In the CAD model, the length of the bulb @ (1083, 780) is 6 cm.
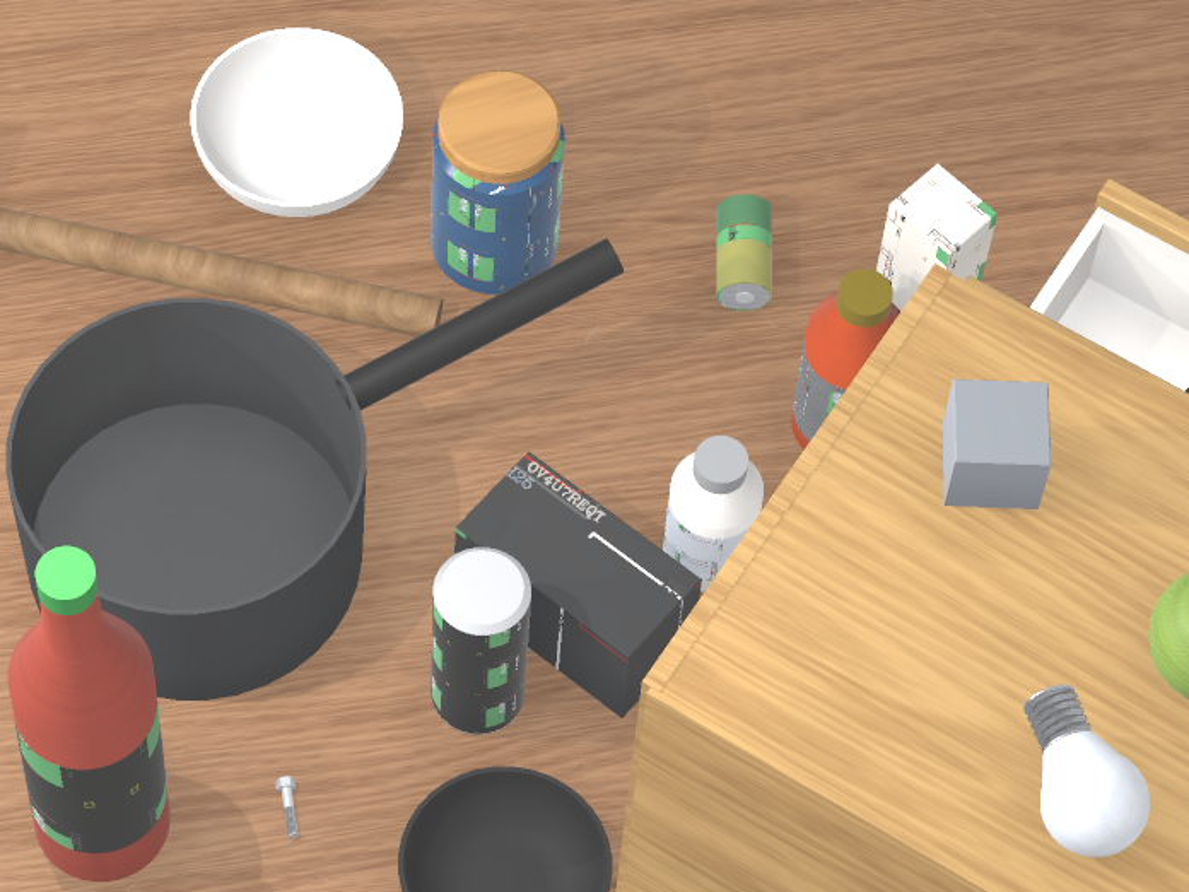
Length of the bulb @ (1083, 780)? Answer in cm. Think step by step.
Real size: about 6.0 cm (as stated)
Answer: 6.0 cm
